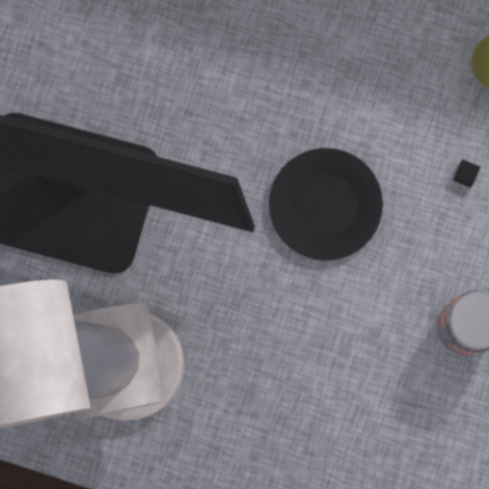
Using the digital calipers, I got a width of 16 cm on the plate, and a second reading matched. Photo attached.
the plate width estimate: 16 cm
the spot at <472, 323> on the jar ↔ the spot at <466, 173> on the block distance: 25 cm
